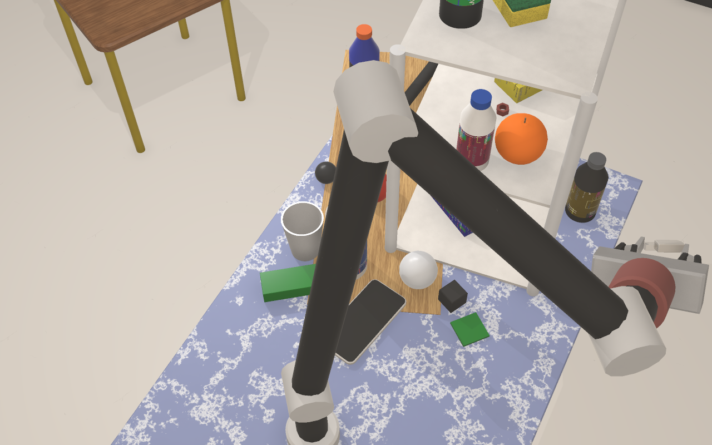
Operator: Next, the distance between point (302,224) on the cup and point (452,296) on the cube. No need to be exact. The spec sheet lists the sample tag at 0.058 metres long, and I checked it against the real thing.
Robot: 0.3 metres.
